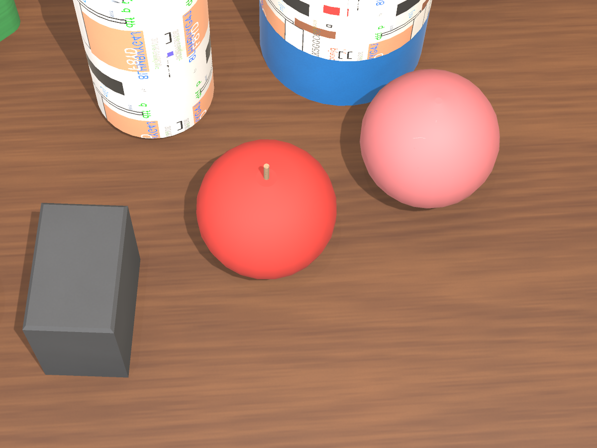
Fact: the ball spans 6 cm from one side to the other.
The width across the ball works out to 6 cm.
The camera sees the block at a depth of 45 cm.
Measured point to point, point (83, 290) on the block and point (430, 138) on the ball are 16 cm apart.
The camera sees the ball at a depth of 48 cm.
